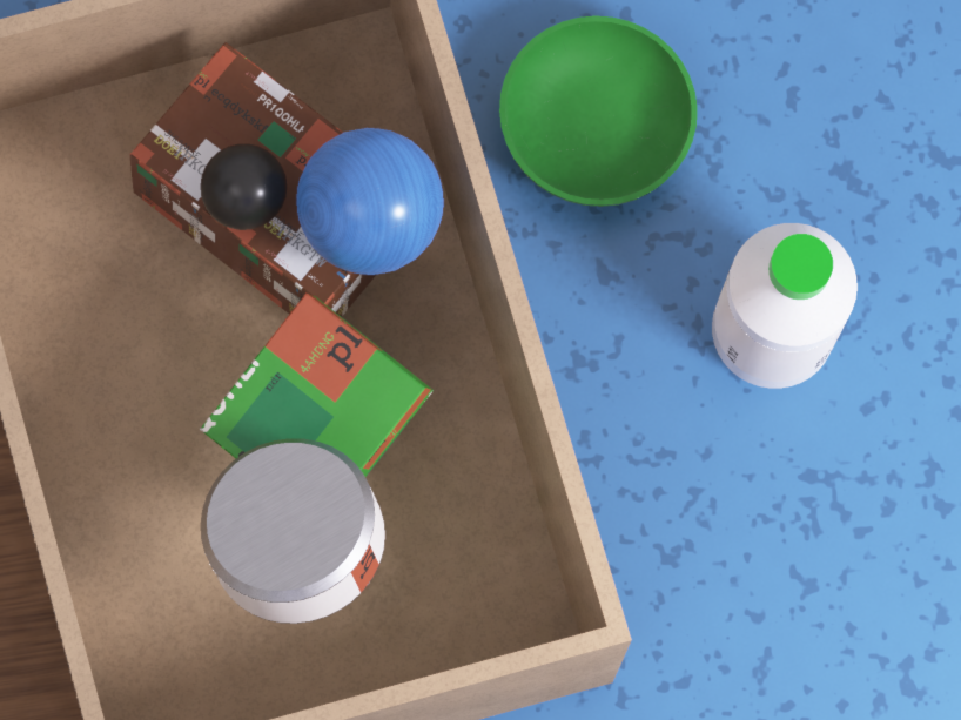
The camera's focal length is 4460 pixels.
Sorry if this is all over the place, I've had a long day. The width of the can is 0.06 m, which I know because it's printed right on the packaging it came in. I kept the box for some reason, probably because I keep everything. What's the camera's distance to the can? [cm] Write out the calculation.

Real span ≈ 6.0 cm (given)
Endpoints: (213, 570), (372, 491)
Apparent span = sqrt((372 - 213)^2 + (570 - 491)^2) = 178 px
Distance = focal length * real span / apparent span = 4460 * 6.0 / 178 = 150.3 cm
